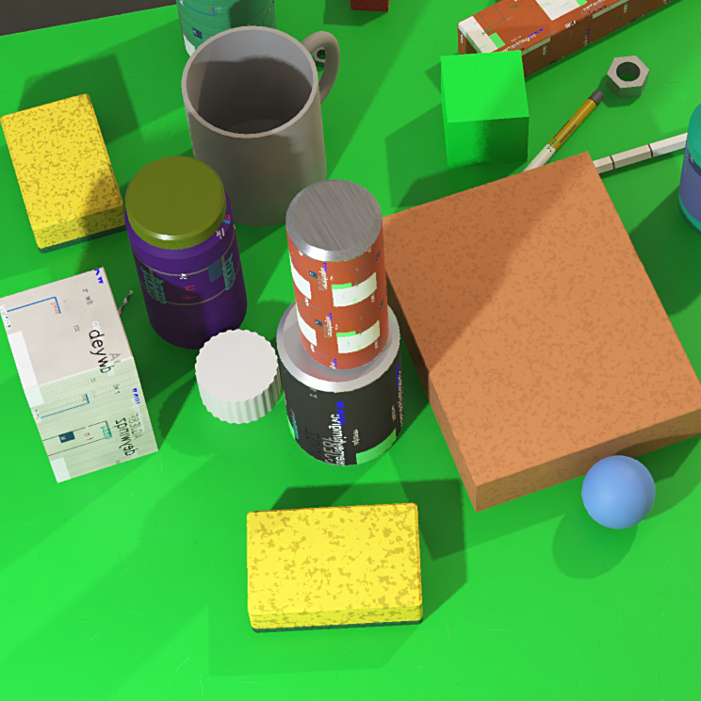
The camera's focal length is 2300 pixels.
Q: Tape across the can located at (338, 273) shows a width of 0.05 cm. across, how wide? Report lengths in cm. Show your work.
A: 0.05 cm can't be right, so I'll go by the picture.
Depth ≈ 128.8 cm
Endpoints: (292, 277), (385, 271)
Size in the image = √((385 − 292)² + (277 − 271)²) = 93 px
Real size = depth × size in the image ÷ focal length = 128.8 × 93 ÷ 2300 = 5.2 cm
